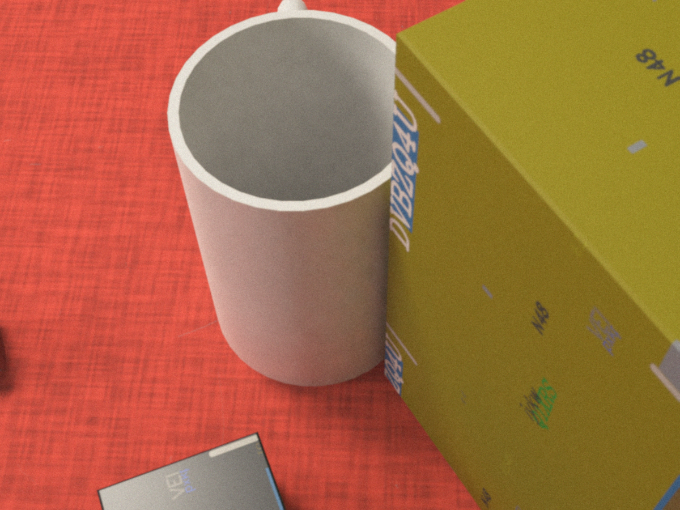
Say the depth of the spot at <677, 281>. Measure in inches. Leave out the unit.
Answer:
7.2
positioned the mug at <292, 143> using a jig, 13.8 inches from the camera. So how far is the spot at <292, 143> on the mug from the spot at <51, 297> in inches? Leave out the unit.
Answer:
4.2
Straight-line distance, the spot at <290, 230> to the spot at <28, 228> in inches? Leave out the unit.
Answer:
6.3
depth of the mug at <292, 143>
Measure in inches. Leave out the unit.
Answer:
13.8
